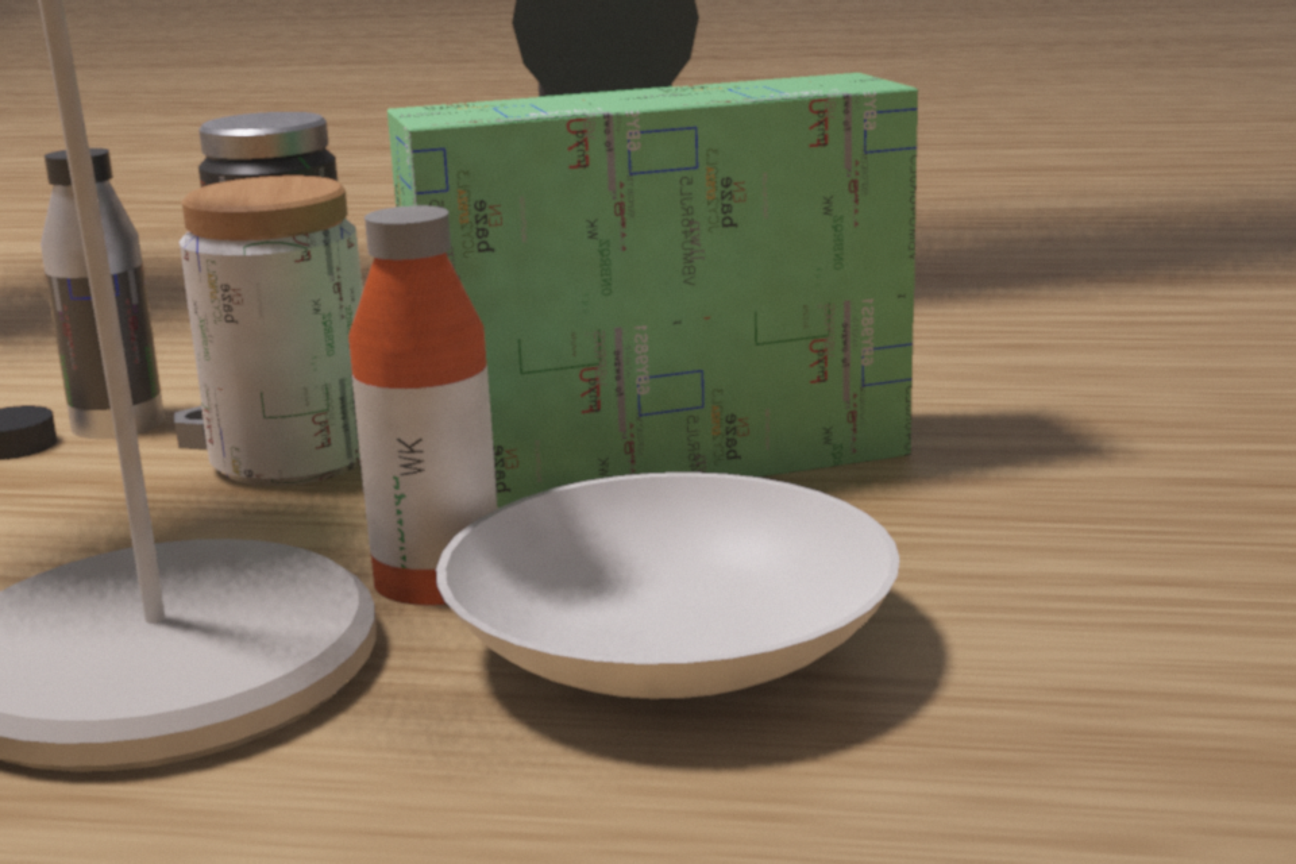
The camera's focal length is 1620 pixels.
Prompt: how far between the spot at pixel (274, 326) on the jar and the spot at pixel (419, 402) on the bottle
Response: 148 millimeters

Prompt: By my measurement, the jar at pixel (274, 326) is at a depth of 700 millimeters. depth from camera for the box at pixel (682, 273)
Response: 678 millimeters

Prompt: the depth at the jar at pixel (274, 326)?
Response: 700 millimeters

